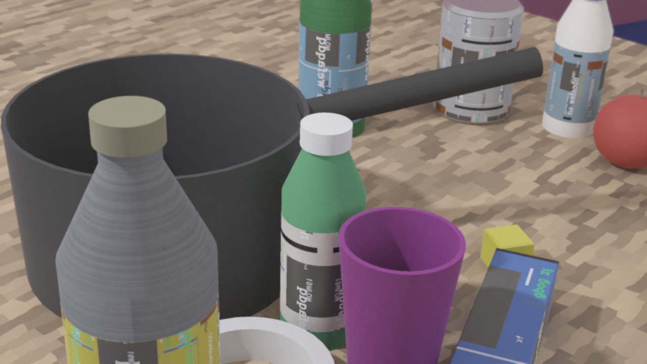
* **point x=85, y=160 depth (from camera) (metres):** 0.72
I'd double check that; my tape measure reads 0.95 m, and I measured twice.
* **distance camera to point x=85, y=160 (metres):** 0.95
